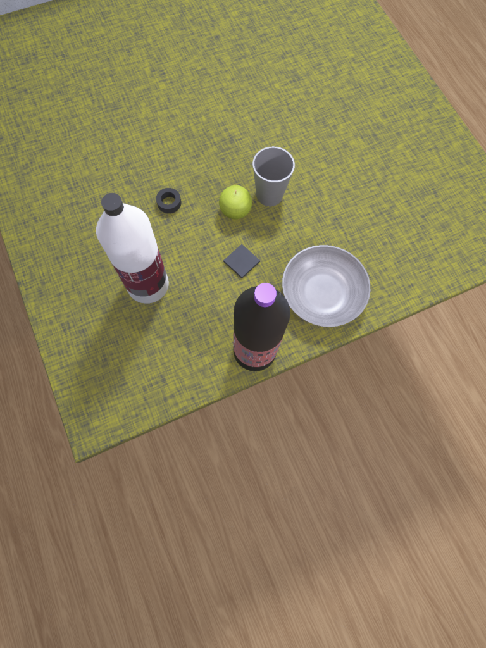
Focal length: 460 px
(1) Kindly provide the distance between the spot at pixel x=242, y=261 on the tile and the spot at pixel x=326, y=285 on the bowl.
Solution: 187 mm.
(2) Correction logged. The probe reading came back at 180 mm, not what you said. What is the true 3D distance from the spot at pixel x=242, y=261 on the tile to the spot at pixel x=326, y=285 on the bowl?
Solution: 180 mm.
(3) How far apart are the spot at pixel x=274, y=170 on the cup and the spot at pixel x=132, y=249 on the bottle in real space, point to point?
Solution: 413 mm.
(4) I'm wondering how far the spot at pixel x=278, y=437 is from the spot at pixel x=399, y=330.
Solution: 612 mm.
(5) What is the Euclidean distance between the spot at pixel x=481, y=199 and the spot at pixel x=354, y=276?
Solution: 362 mm.
